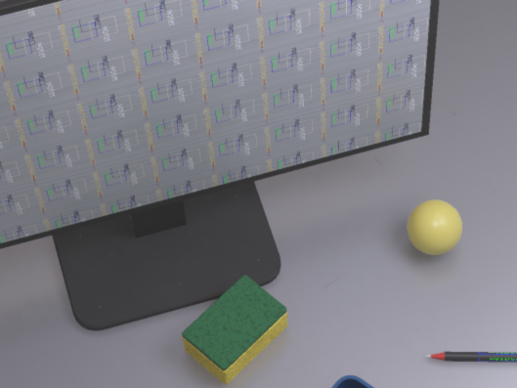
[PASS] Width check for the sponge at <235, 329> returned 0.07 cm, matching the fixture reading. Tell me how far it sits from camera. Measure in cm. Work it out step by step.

0.07 cm can't be right, so I'll go by the picture.
Physical size ~ 6.6 cm
Opposite edges: (212, 304), (258, 352)
Size in the image = sqrt((258 - 212)**2 + (352 - 304)**2) = 66 px
Focal length ~ 1690 px
Distance = focal length * physical size / size in the image = 1690 * 6.6 / 66 = 169.0 cm
